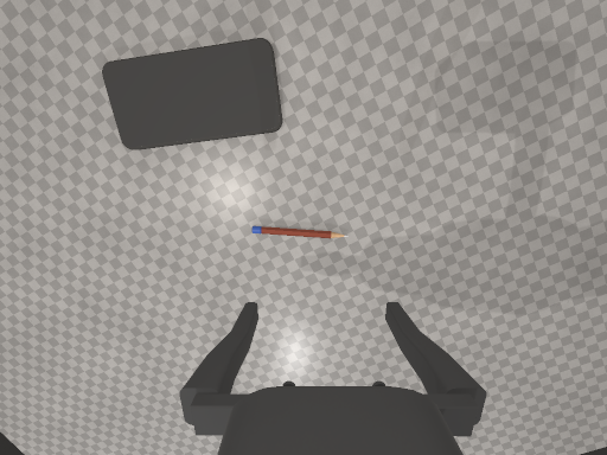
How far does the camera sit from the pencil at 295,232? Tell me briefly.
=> The pencil at 295,232 sits about 22.8 centimetres away.
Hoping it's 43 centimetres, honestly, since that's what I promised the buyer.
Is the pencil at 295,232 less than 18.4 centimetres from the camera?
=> Nope
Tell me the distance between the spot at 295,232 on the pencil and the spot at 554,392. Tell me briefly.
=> About 33.9 centimetres, straight-line.
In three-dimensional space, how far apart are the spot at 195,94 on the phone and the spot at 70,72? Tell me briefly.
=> That's roughly 11.1 centimetres.
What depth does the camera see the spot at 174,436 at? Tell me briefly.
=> Estimated at 30.9 centimetres.
